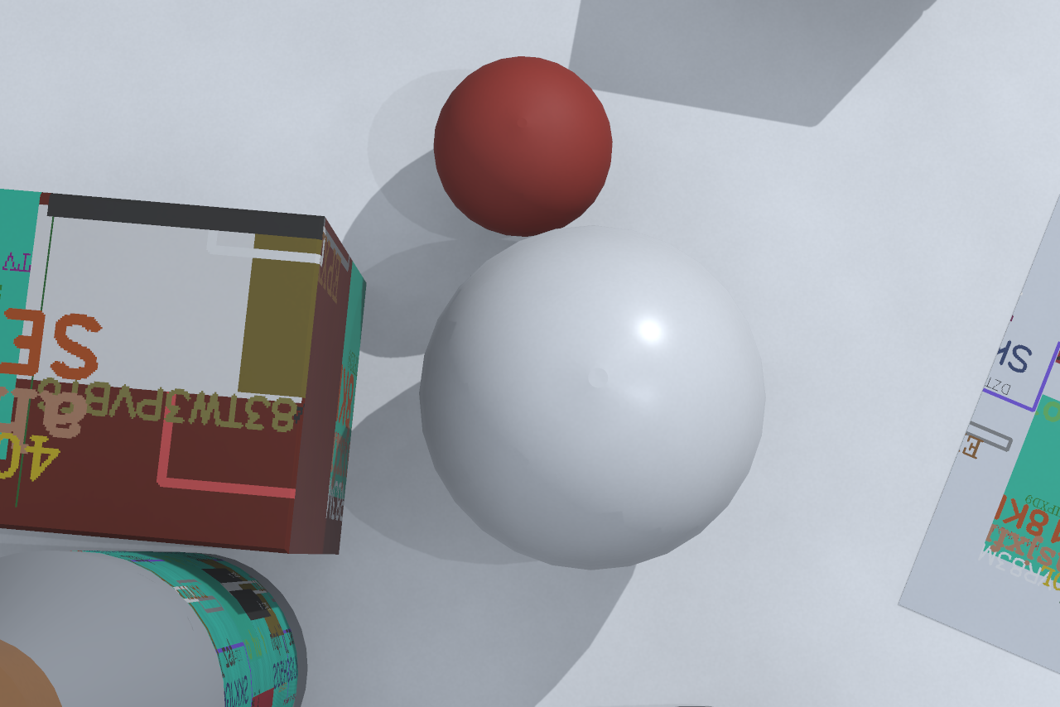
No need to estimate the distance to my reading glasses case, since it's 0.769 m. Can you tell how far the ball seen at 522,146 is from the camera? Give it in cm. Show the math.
Actual size ≈ 3.9 cm
Edge pixels: (457, 86), (588, 207)
Apparent size = √((588 - 457)² + (207 - 86)²) = 178 px
Focal length ≈ 1580 px
Depth = focal length · actual size / apparent size = 1580 · 3.9 / 178 = 34.6 cm
